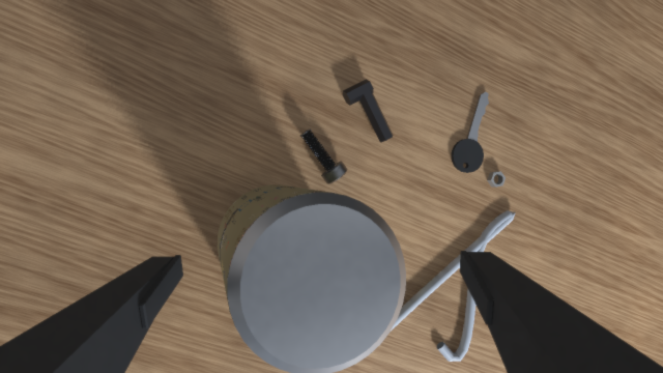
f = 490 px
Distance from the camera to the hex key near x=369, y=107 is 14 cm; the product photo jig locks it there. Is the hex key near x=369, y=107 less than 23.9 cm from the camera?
yes
